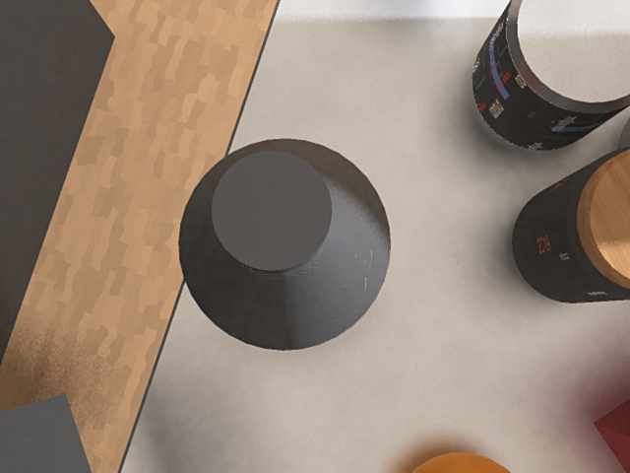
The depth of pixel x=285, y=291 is 331 mm.
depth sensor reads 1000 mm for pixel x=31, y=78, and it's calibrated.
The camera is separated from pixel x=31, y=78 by 1000 mm.
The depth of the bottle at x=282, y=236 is 240 mm.
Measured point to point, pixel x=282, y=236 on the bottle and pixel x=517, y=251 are 279 mm apart.
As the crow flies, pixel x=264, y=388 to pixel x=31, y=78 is 590 mm.
